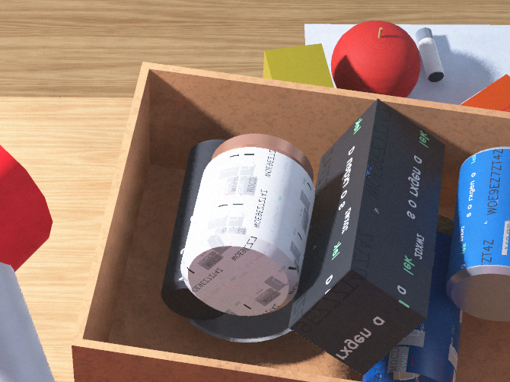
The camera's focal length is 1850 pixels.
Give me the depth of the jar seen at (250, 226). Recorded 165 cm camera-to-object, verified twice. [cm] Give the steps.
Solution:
Depth ≈ 165.0 cm (from the question)
No estimate is needed, so the answer is 165.0 cm.
